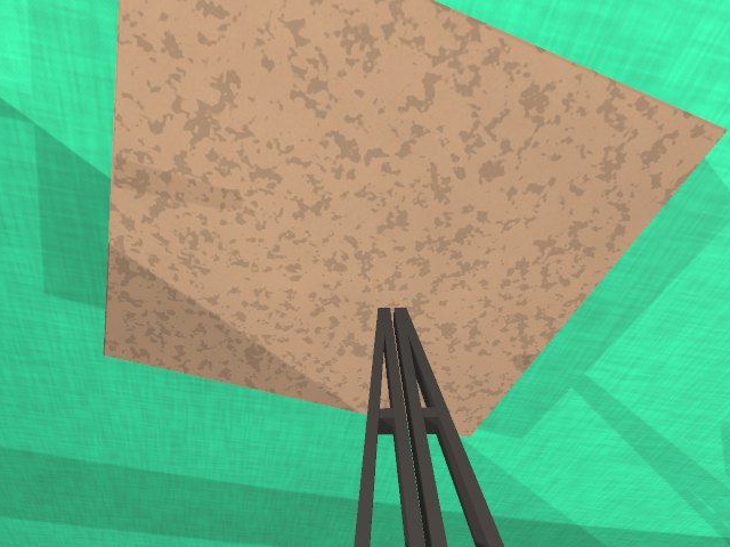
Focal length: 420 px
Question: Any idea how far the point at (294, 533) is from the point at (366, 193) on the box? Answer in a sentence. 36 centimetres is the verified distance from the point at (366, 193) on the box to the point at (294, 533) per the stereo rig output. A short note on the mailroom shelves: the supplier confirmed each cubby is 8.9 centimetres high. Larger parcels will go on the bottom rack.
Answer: The distance from the point at (366, 193) on the box to the point at (294, 533) is 36 centimetres.

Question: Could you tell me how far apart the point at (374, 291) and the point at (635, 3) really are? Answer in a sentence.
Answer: Taking depth into account, the point at (374, 291) and the point at (635, 3) are 15 centimetres apart.

